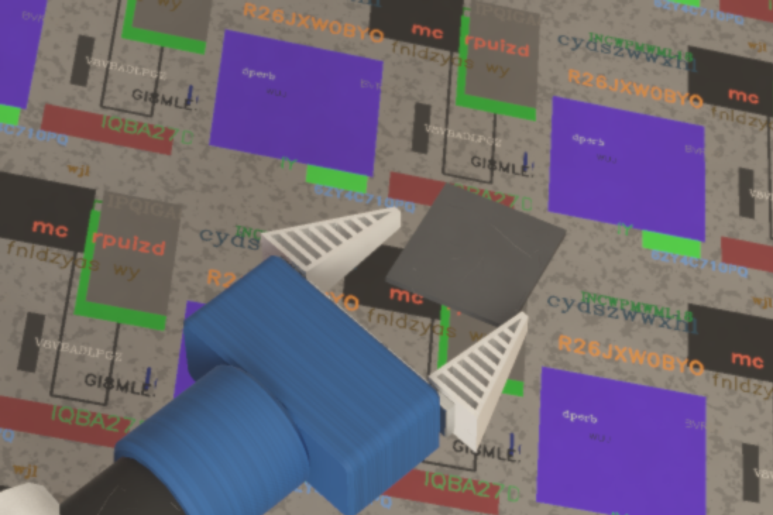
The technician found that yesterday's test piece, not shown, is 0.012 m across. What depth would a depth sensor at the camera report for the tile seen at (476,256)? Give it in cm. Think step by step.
True size ≈ 6.5 cm
Endpoints: (415, 230), (538, 281)
Size in the image = √((538 - 415)² + (281 - 230)²) = 133 px
Focal length ≈ 2640 px
Depth = focal length · true size / size in the image = 2640 · 6.5 / 133 = 129.0 cm
